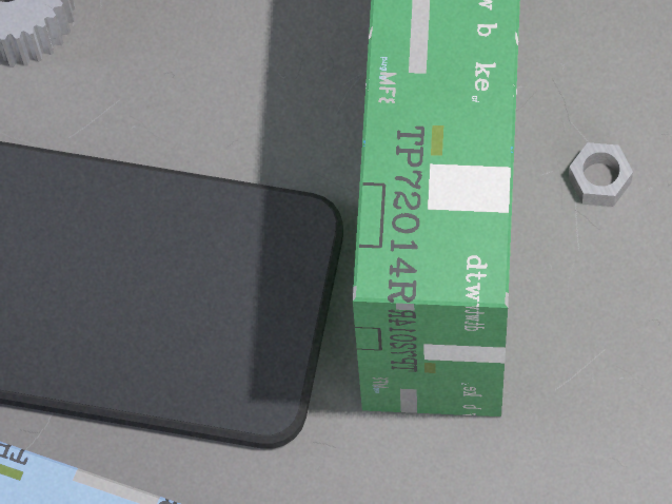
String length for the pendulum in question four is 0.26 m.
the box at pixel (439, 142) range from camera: 0.74 m
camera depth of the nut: 0.83 m
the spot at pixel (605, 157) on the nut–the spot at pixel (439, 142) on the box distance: 0.1 m
